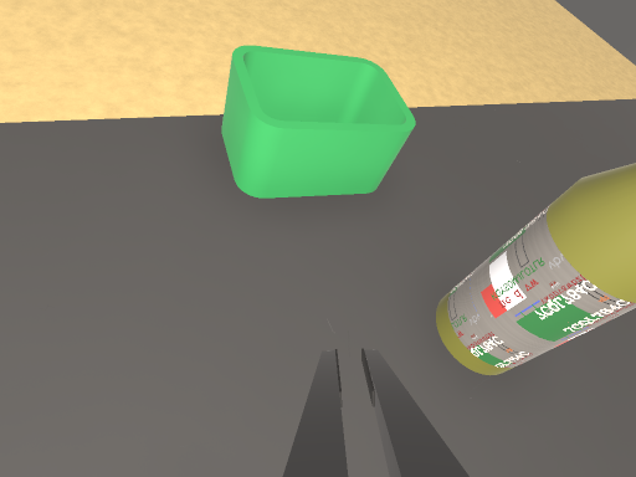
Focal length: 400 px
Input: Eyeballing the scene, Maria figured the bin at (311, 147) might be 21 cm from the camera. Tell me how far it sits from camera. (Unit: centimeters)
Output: 26.1 cm
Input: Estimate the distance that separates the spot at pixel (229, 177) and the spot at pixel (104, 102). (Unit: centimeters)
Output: 150.6 cm
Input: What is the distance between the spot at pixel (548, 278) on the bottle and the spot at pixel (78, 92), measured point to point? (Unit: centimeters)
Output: 174.9 cm
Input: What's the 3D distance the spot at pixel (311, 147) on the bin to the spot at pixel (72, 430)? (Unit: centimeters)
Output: 19.6 cm
